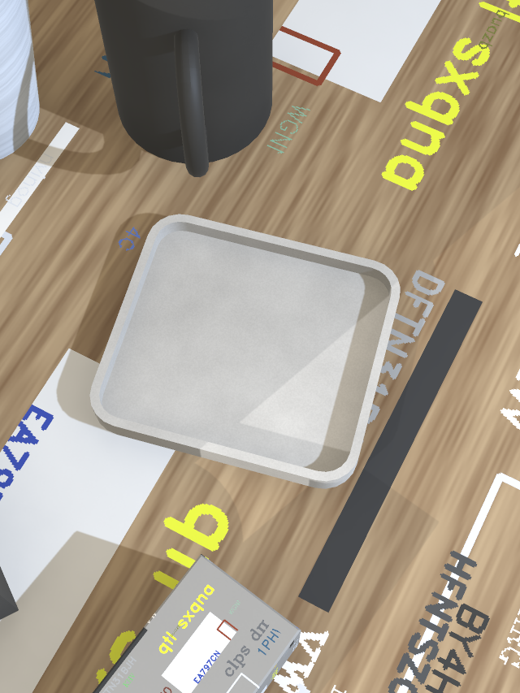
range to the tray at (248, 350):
468 millimetres
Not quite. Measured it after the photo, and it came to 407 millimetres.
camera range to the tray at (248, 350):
407 millimetres
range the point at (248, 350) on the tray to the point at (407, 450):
71 millimetres
